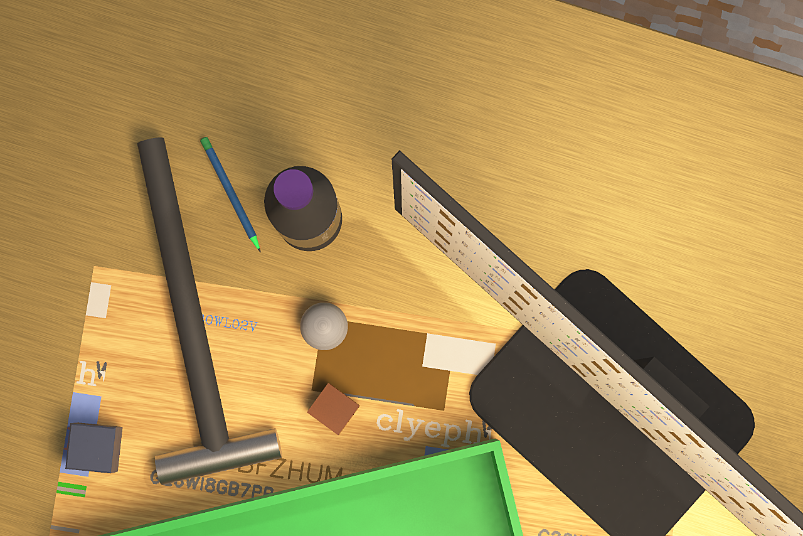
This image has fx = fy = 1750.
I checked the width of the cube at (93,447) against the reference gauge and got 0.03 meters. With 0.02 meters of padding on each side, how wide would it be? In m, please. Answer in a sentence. That would be 0.07 meters.
